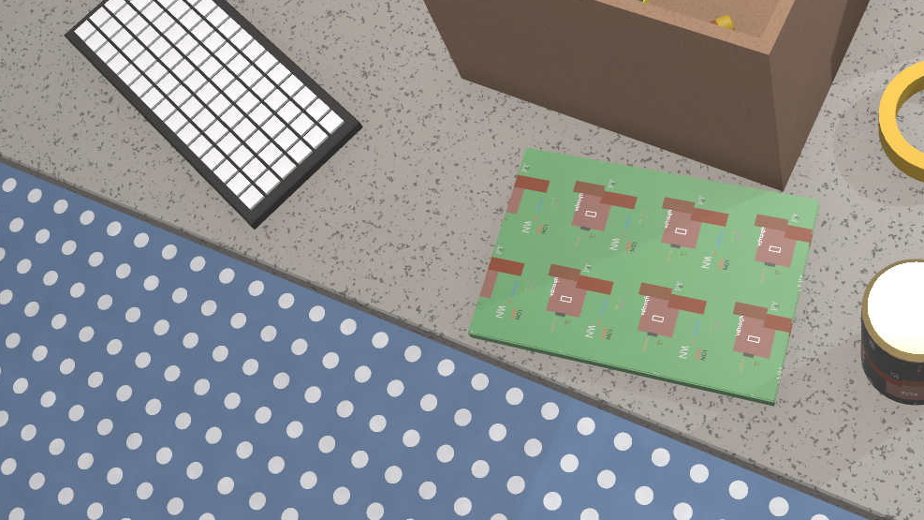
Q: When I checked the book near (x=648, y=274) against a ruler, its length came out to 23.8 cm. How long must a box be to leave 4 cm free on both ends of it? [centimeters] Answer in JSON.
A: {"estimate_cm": 31.8}
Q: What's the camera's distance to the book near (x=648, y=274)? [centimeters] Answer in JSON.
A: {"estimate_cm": 109.9}
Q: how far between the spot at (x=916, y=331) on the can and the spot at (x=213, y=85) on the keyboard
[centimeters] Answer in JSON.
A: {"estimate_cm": 64.1}
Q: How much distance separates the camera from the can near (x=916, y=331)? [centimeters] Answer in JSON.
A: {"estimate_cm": 93.7}
